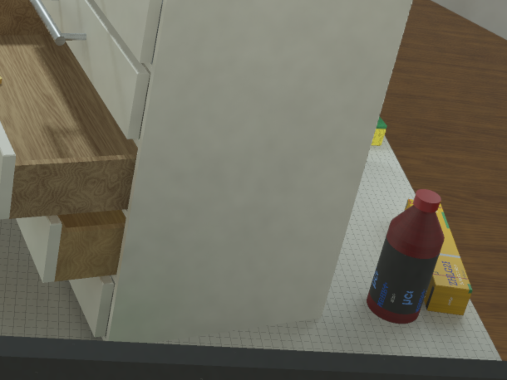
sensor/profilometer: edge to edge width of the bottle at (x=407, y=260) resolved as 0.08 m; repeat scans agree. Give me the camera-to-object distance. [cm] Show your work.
Real size = 8.0 cm, as given
Edges: (382, 247), (434, 264)
Size in pixels = sqrt((434 - 382)**2 + (264 - 247)**2) = 55 px
Focal length ~ 1030 px
Distance = focal length * real size / size in pixels = 1030 * 8.0 / 55 = 149.8 cm
